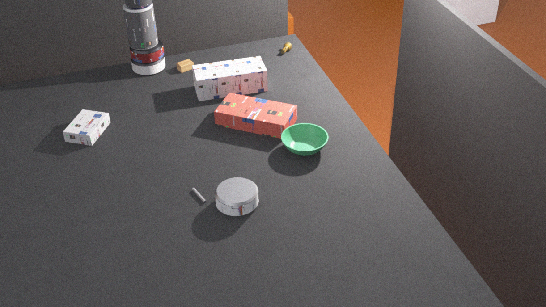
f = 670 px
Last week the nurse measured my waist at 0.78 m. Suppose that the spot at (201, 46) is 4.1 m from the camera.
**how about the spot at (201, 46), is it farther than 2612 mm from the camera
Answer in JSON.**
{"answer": true}

